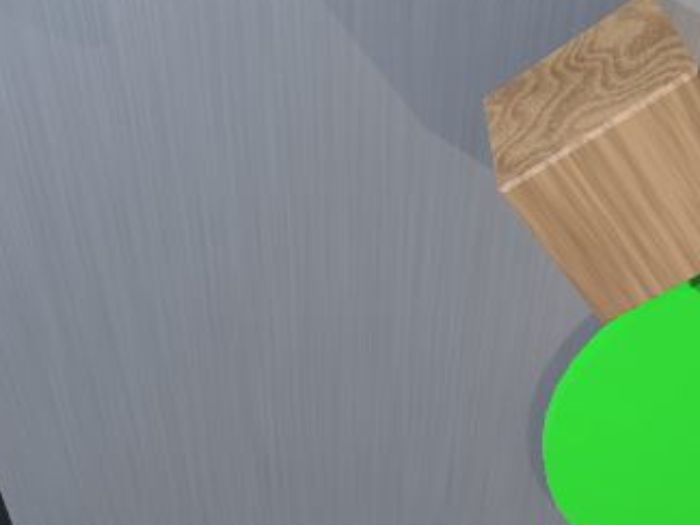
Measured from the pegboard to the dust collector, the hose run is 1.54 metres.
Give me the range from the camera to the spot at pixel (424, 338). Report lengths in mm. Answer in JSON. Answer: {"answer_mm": 170}
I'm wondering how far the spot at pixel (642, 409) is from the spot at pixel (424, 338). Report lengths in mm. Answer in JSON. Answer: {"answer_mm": 47}
